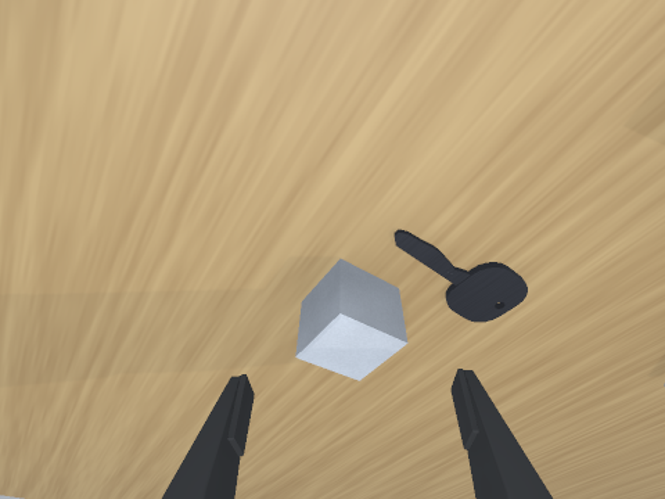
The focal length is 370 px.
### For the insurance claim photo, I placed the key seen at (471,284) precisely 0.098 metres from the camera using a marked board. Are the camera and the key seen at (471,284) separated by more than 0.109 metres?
nope

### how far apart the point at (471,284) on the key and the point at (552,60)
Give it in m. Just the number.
0.055

